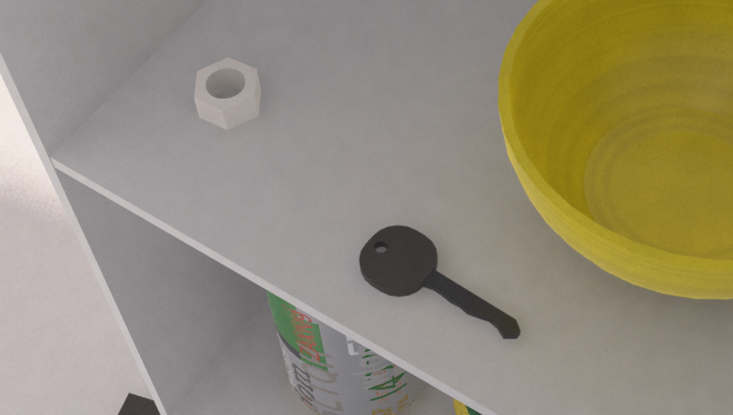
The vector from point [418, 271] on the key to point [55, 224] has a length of 54.9 centimeters.
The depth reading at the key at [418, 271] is 35.4 centimeters.
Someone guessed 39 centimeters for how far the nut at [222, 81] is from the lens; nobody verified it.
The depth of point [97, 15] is 38.1 centimeters.
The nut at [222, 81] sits 40 centimeters from the camera.
